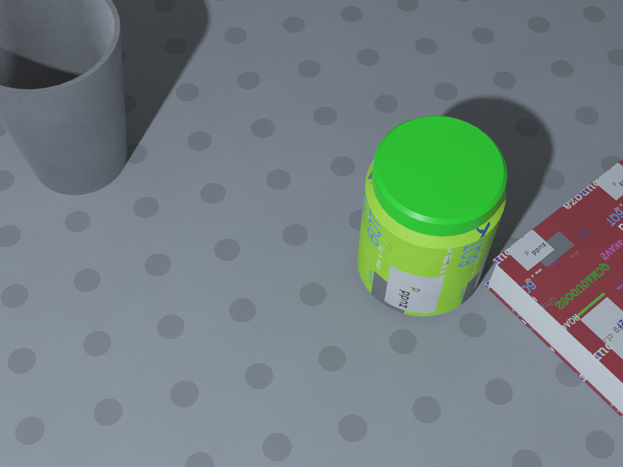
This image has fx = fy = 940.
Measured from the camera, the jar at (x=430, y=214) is 45.2 cm away.
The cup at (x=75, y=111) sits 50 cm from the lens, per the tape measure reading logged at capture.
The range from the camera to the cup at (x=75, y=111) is 50 cm.
